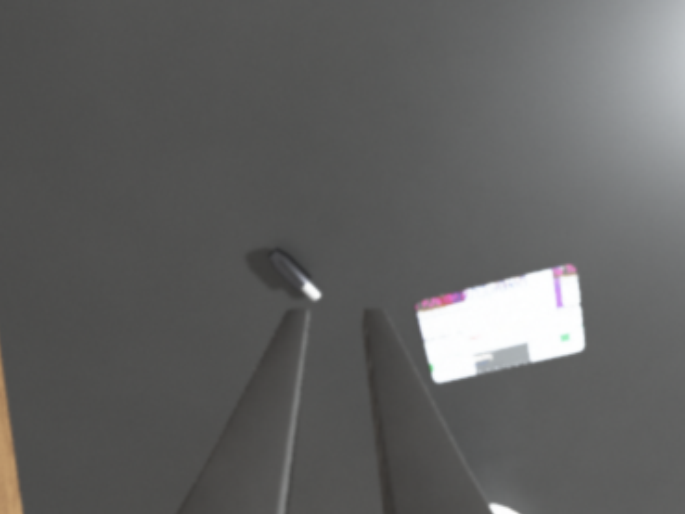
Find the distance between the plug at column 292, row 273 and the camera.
Roughly 0.238 meters
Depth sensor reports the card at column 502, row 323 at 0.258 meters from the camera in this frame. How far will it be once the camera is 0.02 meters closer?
0.238 meters
